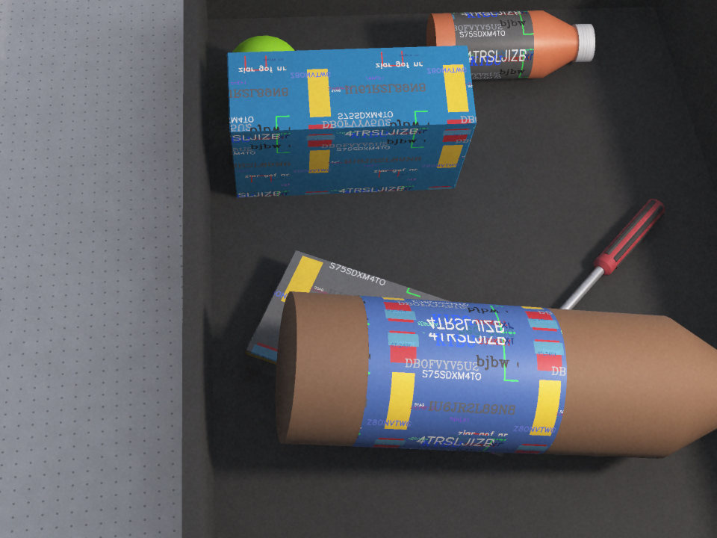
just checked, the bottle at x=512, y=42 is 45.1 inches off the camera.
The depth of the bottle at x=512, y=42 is 45.1 inches.
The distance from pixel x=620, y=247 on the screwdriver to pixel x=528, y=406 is 11 inches.
